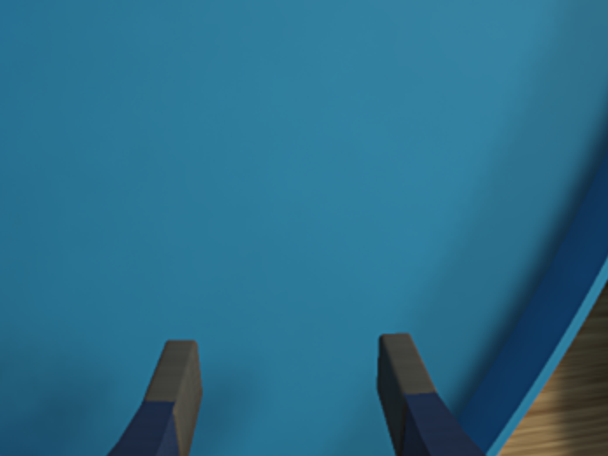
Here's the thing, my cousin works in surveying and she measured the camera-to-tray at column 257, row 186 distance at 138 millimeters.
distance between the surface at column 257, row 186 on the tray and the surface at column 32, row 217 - 61 millimeters
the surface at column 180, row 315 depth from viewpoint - 146 millimeters
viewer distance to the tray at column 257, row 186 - 138 millimeters
